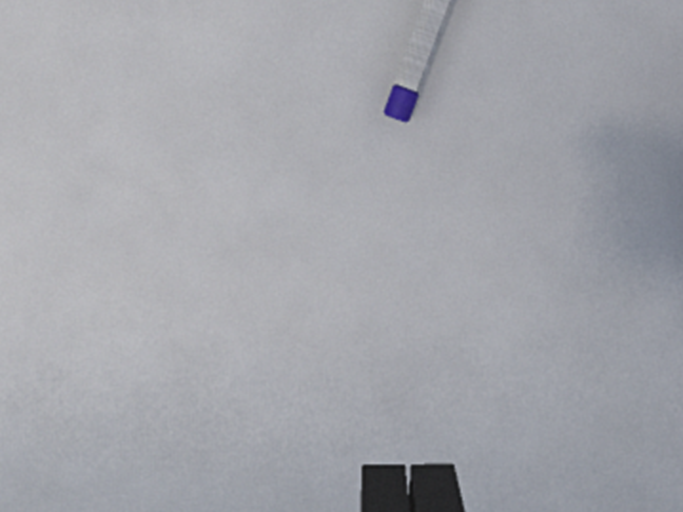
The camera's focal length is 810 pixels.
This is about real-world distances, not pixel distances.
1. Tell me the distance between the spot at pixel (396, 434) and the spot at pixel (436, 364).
approximately 0.037 m
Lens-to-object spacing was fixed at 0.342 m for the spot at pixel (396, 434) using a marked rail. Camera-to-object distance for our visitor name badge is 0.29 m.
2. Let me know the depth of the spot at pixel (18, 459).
approximately 0.325 m
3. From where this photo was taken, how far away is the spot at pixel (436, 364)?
approximately 0.335 m
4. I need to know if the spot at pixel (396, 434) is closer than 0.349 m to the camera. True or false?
true
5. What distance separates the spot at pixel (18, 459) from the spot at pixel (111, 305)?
approximately 0.075 m
